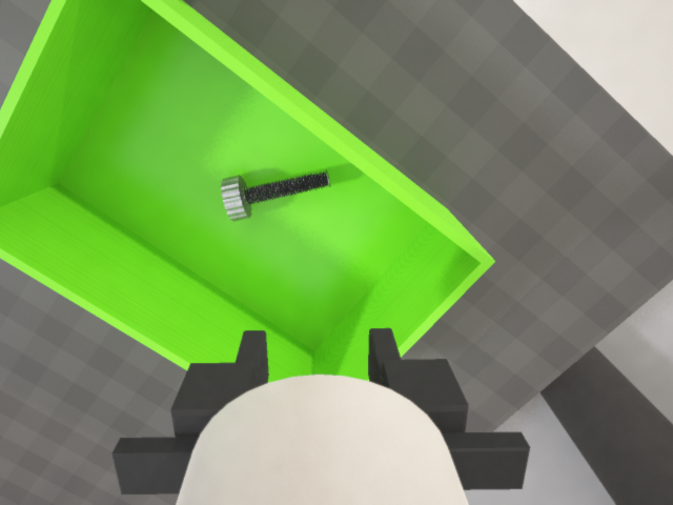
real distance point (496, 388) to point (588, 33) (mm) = 1086
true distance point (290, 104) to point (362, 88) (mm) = 86
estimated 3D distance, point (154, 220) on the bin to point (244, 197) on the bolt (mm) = 62
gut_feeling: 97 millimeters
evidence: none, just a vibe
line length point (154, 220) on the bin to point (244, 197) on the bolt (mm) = 62
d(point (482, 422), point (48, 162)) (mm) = 314
